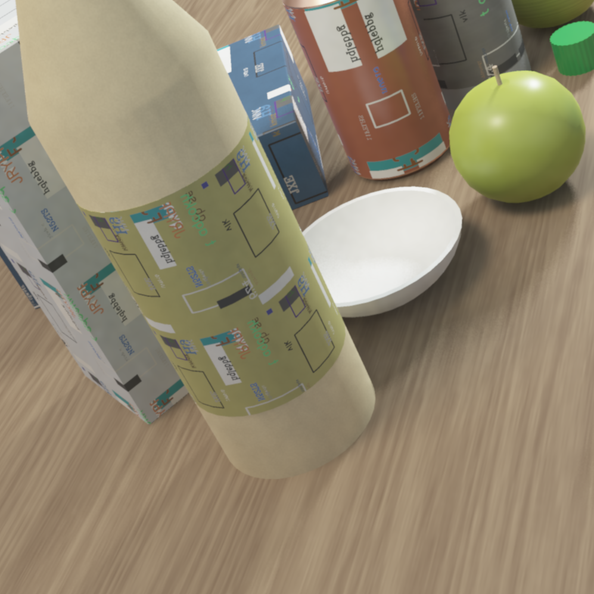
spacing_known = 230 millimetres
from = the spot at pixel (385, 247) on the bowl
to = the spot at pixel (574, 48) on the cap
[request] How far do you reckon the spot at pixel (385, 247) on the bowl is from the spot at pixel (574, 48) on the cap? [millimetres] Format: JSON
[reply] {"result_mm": 230}
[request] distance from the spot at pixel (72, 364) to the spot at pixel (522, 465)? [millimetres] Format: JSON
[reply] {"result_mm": 371}
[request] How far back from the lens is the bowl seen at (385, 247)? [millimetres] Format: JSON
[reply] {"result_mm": 768}
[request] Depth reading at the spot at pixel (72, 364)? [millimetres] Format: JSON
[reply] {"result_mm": 814}
